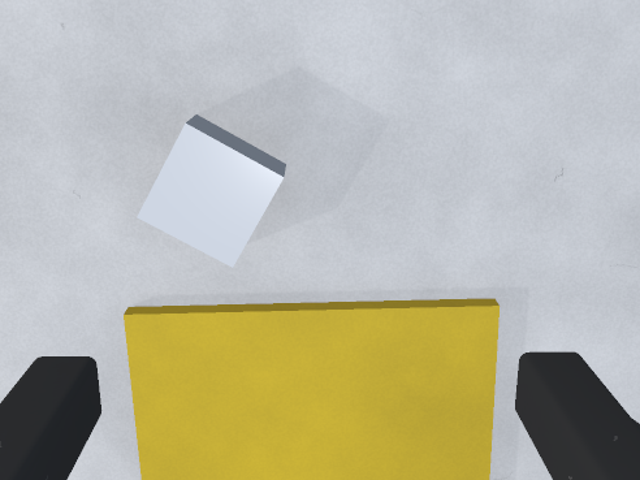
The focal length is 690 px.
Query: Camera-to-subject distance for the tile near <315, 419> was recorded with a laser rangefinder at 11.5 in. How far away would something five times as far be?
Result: That would be 57.5 in.
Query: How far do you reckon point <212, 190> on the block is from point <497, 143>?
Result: It comes to 4.3 in.
